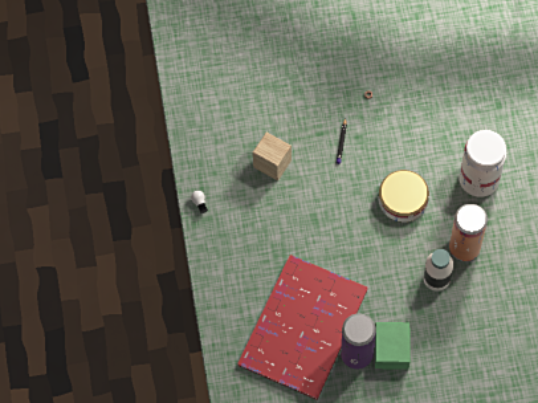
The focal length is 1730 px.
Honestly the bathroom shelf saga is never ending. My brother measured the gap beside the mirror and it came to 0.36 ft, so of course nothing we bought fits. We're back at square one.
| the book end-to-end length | 0.7 ft |
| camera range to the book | 9.4 ft |
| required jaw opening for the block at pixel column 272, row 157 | 0.2 ft |
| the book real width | 0.5 ft |
